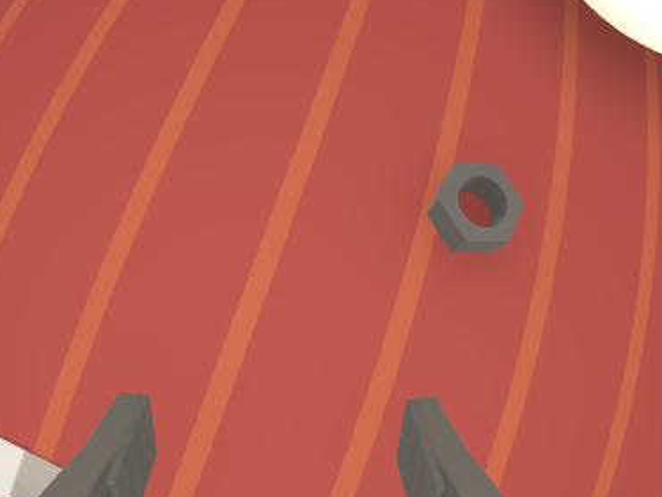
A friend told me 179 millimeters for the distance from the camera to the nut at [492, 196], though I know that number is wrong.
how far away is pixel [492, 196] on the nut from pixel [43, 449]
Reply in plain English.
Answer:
They're about 165 millimeters apart.
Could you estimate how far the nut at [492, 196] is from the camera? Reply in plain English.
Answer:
I'd estimate 168 millimeters.
